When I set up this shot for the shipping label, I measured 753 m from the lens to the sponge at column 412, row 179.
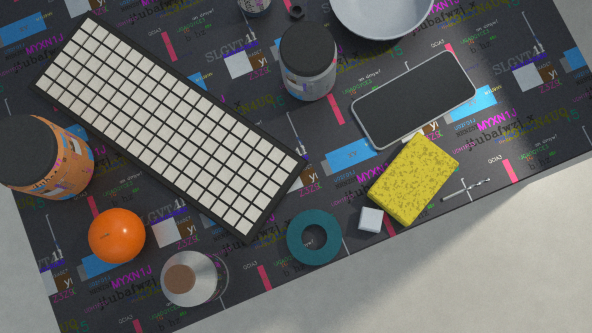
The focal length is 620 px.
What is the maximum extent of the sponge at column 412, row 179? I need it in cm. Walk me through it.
753 m can't be right, so I'll go by the picture.
Distance ≈ 75.3 cm
Endpoints: (385, 212), (438, 147)
Apparent size = √((438 - 385)² + (212 - 147)²) = 84 px
True size = distance × apparent size / focal length = 75.3 × 84 / 620 = 10.2 cm
